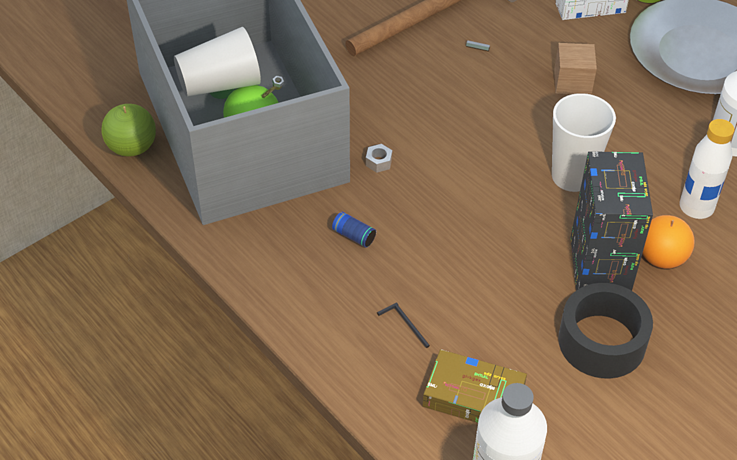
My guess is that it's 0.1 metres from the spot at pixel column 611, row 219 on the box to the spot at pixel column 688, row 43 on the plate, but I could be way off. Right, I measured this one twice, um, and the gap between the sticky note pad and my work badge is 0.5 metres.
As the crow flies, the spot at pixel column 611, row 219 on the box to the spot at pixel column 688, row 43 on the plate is 0.51 metres.
